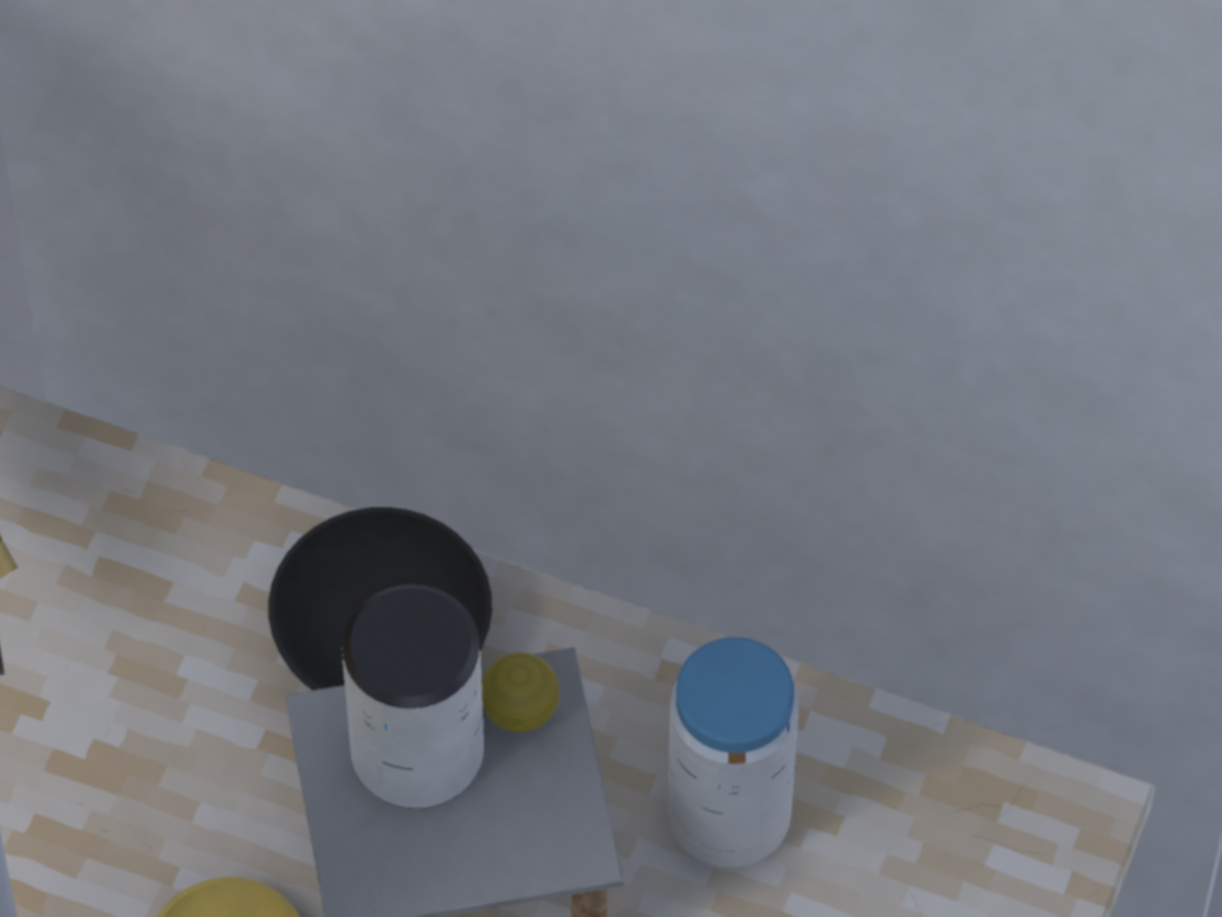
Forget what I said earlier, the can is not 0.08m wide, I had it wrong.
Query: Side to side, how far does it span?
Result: 0.06m.
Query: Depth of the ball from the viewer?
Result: 2.91m.
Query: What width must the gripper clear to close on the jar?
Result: 0.06m.
